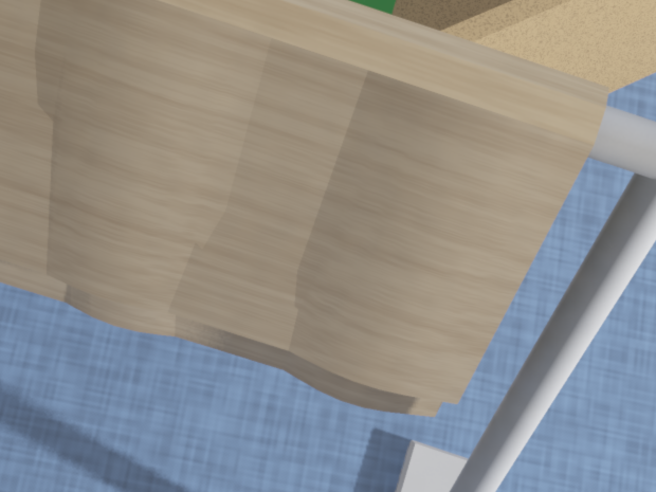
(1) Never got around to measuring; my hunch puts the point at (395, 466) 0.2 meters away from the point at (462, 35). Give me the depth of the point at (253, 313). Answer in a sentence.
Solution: Measured from the camera, the point at (253, 313) is 0.62 meters away.
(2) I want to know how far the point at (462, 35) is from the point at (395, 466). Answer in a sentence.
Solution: Going straight from the point at (462, 35) to the point at (395, 466) covers 0.19 meters.
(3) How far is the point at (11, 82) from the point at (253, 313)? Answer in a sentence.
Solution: The vector from the point at (11, 82) to the point at (253, 313) has a length of 0.12 meters.
